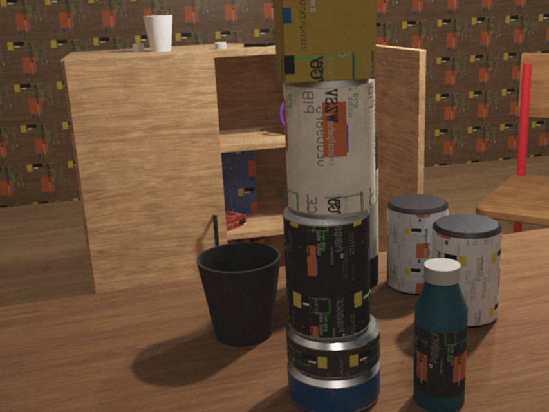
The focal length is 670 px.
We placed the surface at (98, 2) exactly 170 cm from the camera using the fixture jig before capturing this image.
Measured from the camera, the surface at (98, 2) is 170 cm away.
